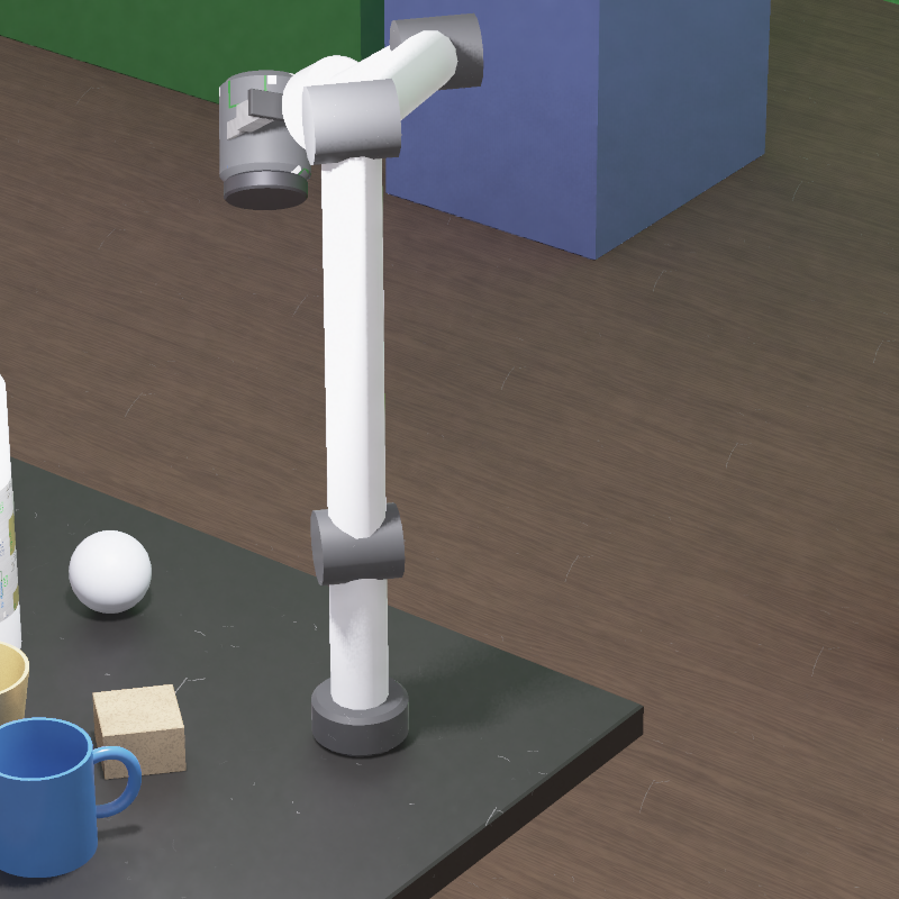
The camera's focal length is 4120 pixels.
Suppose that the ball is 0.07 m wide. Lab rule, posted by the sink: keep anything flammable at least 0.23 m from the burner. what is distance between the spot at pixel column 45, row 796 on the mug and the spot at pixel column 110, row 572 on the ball roughly 0.37 m
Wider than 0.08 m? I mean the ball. no
